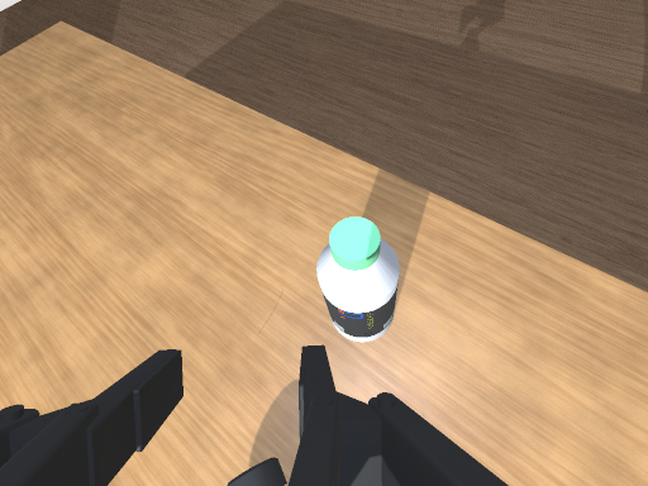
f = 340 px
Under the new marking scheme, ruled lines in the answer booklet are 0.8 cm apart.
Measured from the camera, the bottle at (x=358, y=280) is 21 cm away.
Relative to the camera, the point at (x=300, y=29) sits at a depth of 231.2 cm.
